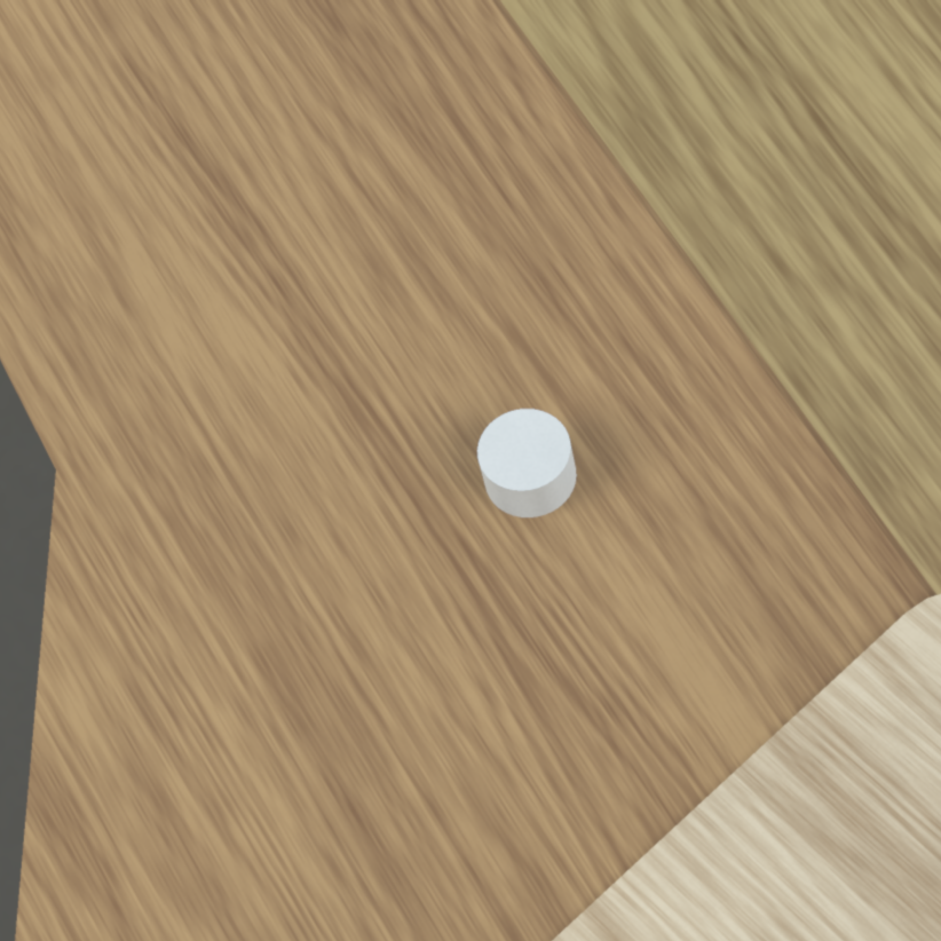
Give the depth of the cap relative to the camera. 634 millimetres
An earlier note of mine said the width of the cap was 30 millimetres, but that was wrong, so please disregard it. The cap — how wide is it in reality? 19 millimetres
